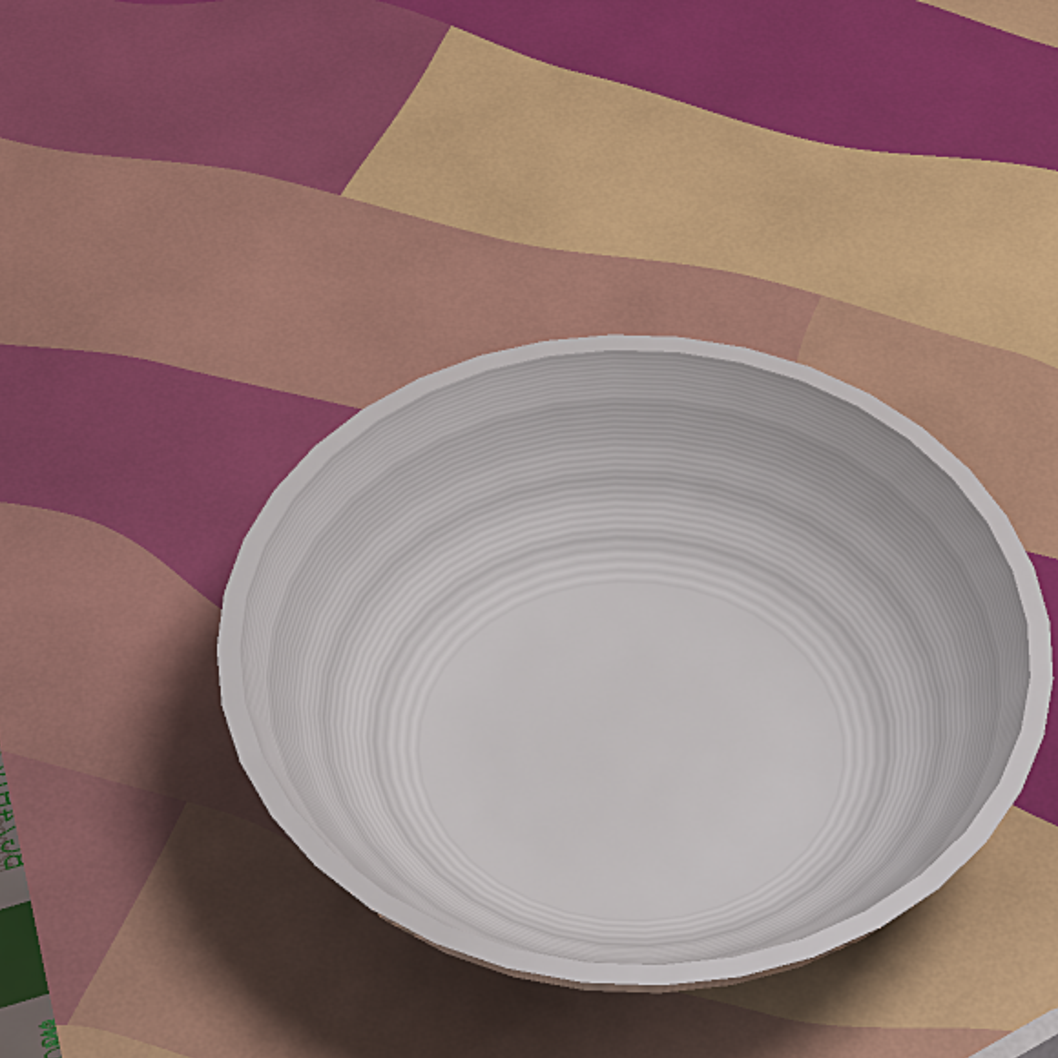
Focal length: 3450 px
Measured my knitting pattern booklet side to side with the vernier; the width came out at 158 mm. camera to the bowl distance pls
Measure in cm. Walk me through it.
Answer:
Real span ≈ 11.1 cm
Edges: (219, 663), (1051, 663)
Span in pixels = 1051 − 219 = 832 px
Distance = focal length × real span ÷ span in pixels = 3450 × 11.1 ÷ 832 = 46.0 cm
